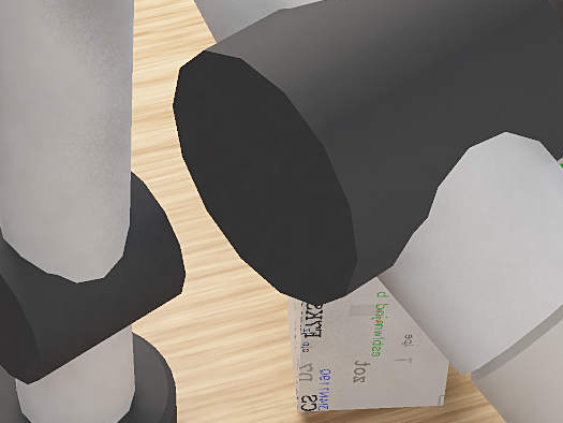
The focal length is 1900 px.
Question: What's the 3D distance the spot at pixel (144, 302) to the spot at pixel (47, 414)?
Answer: Approx. 8.9 centimetres.

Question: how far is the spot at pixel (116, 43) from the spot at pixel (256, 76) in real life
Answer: Approx. 27.1 centimetres.

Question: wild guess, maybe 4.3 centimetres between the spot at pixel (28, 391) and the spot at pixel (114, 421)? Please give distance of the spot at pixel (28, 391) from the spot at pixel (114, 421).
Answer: Approx. 4.6 centimetres.

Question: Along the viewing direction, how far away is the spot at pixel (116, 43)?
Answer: Approx. 74.6 centimetres.

